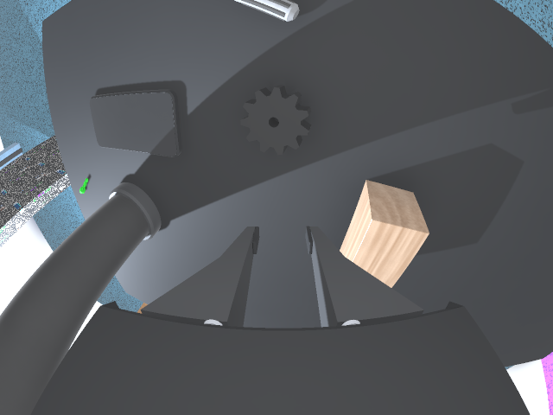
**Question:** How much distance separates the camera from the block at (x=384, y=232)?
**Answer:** About 0.148 m.

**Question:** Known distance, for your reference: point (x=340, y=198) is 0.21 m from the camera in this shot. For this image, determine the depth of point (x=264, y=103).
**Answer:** About 0.16 m.

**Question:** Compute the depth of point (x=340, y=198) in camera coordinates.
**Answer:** 0.21 m.

